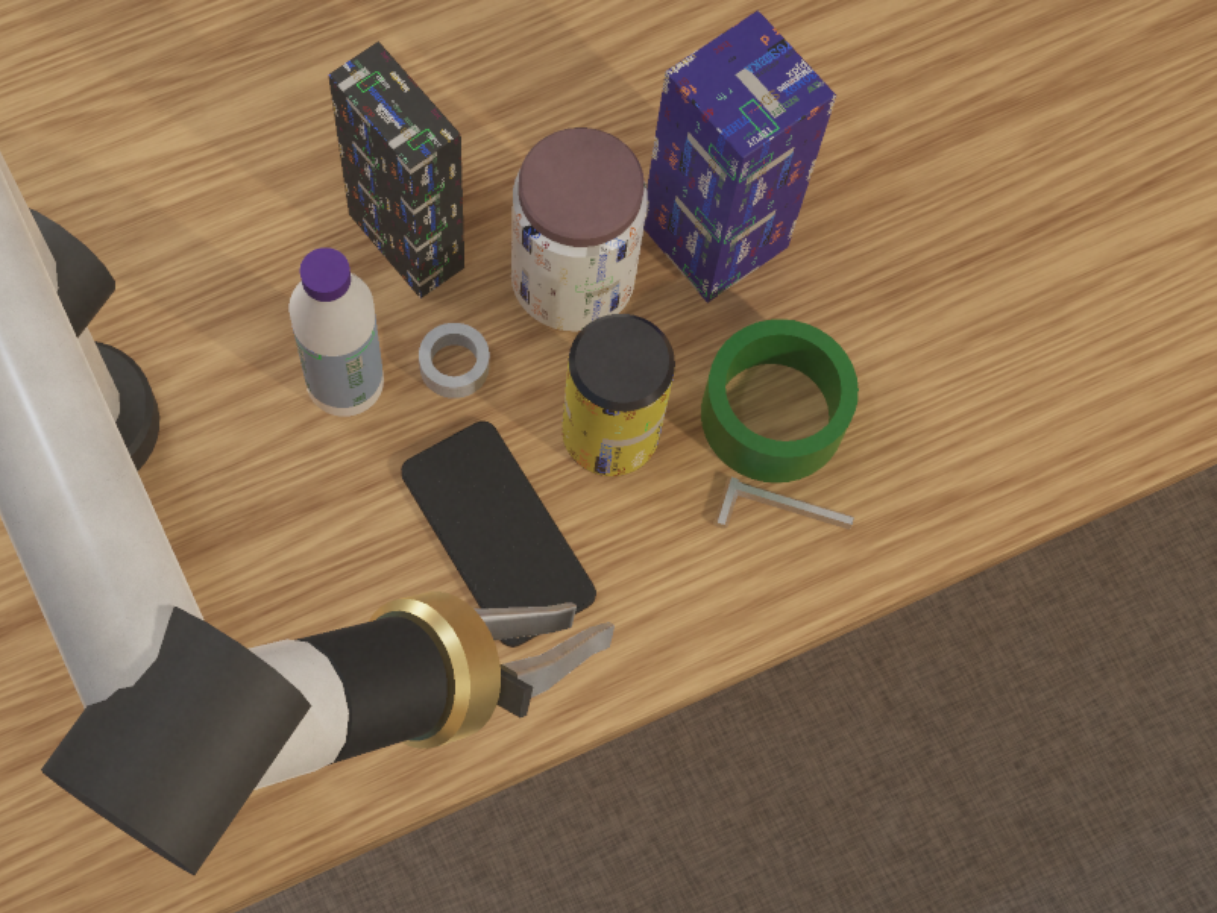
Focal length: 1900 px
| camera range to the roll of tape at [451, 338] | 130 centimetres. |
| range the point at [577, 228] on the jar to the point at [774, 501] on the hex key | 23 centimetres. |
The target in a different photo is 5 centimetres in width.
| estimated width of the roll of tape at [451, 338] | 5 centimetres. |
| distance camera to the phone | 126 centimetres. |
